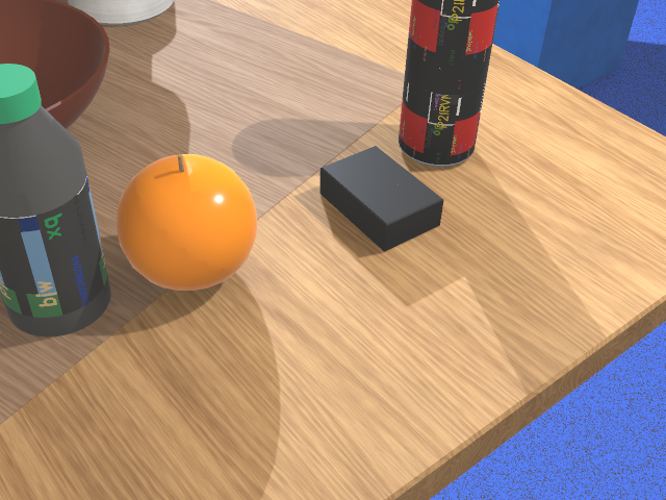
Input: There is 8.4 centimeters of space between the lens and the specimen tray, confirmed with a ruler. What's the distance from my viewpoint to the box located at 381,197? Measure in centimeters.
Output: 50.9 centimetres
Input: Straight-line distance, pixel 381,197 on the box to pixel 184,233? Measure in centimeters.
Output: 13.5 centimetres
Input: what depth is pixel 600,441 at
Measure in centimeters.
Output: 123.1 centimetres
